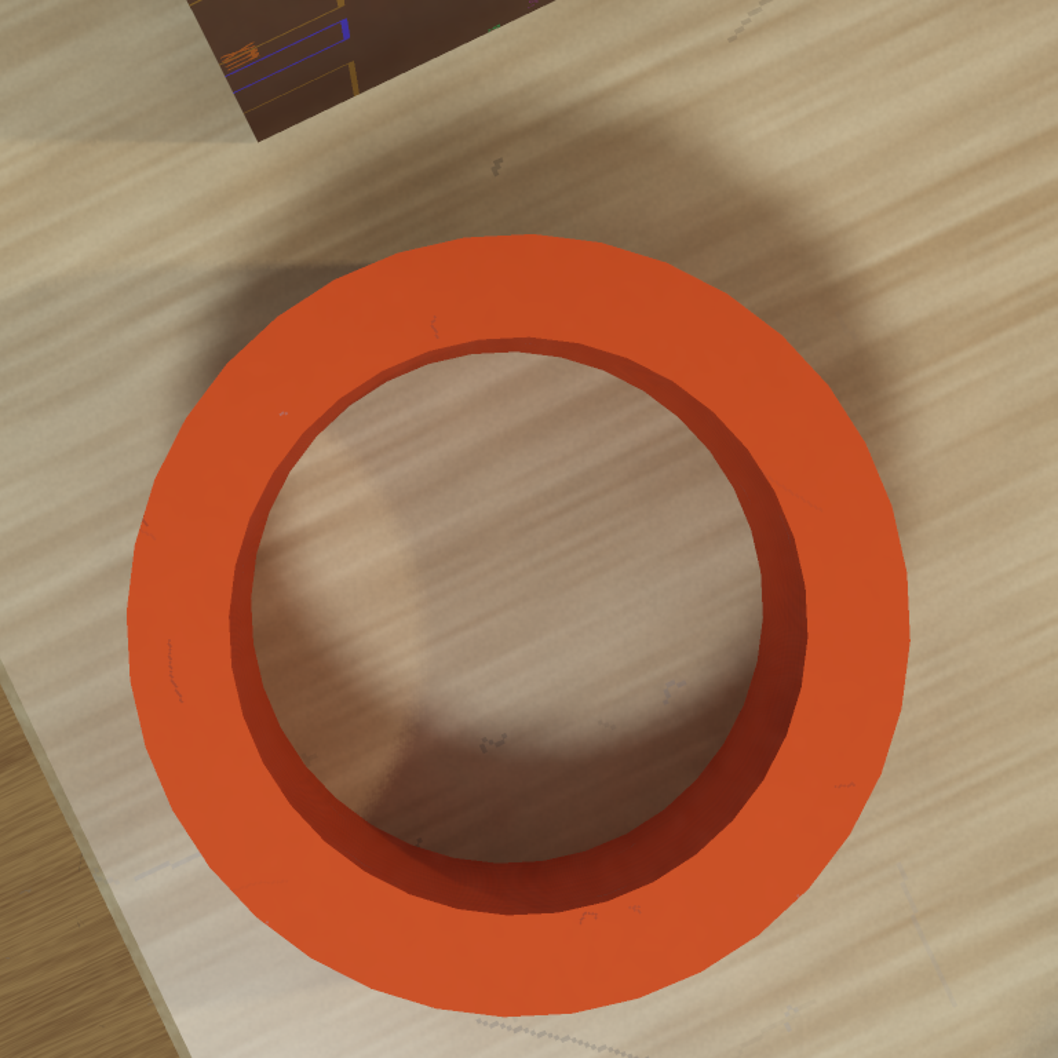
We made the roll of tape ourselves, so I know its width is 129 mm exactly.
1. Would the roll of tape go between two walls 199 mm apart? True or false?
True.
